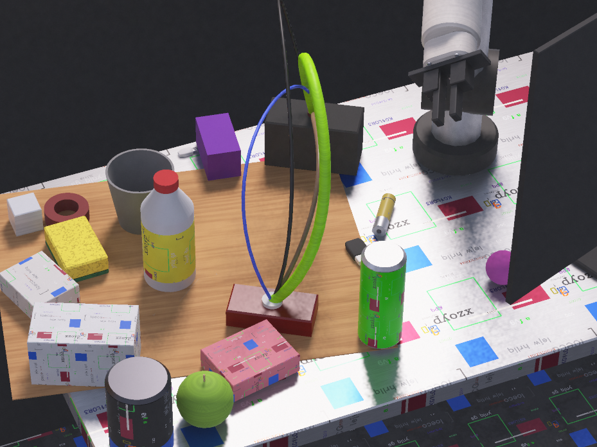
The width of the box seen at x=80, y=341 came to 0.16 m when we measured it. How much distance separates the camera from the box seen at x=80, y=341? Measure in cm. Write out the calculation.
True size ≈ 16.0 cm, as given
Edge pixels: (27, 343), (140, 346)
Size in the image = sqrt((140 - 27)^2 + (346 - 343)^2) = 113 px
Focal length ≈ 2020 px
Depth = focal length * true size / size in the image = 2020 * 16.0 / 113 = 286.0 cm
